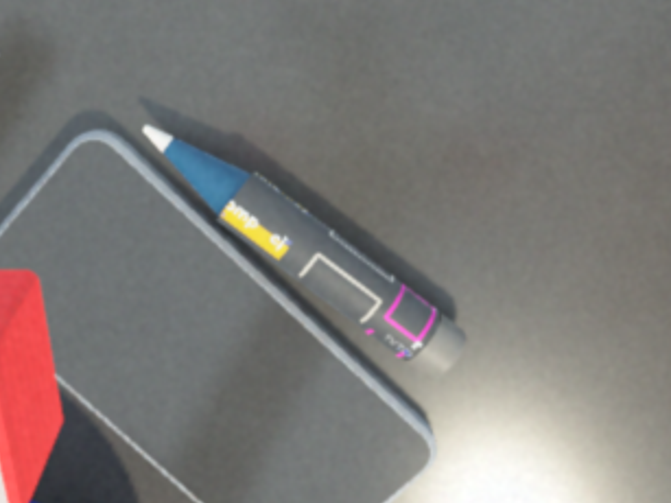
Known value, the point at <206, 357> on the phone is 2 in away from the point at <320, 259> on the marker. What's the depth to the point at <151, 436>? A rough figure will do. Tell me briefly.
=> The point at <151, 436> sits 10 in from the camera.
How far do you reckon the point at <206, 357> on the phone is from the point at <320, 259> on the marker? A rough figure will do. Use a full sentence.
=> Taking depth into account, the point at <206, 357> on the phone and the point at <320, 259> on the marker are 2 in apart.
